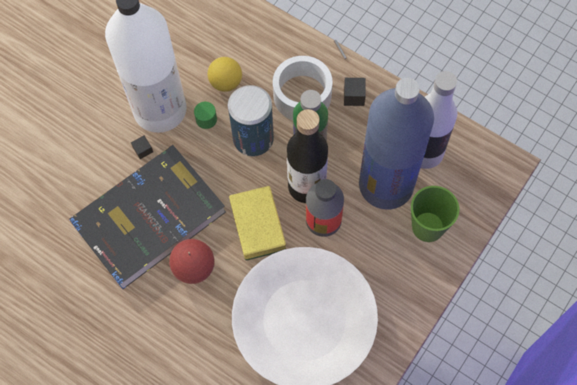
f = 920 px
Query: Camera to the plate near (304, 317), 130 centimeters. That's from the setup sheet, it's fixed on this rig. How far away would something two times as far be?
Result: 260 centimeters
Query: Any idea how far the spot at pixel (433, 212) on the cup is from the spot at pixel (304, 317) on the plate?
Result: 25 centimeters
